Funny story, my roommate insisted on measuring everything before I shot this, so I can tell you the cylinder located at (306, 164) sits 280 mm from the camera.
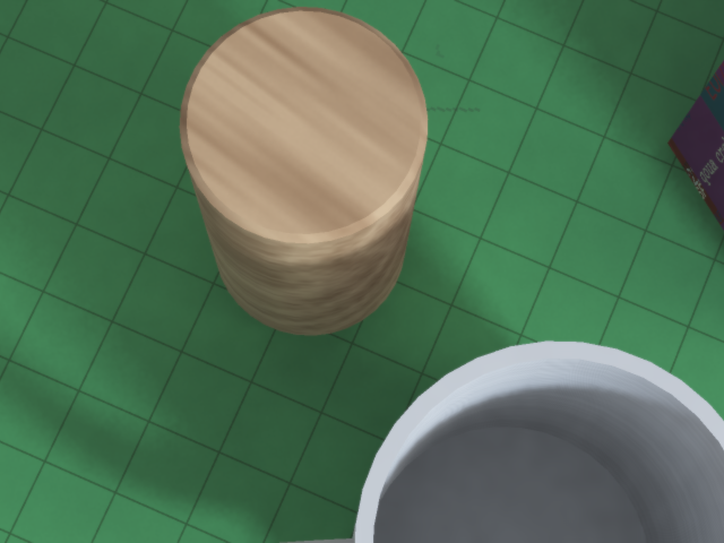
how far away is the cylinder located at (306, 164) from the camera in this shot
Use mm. 280
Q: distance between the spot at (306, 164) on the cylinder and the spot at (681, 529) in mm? 107
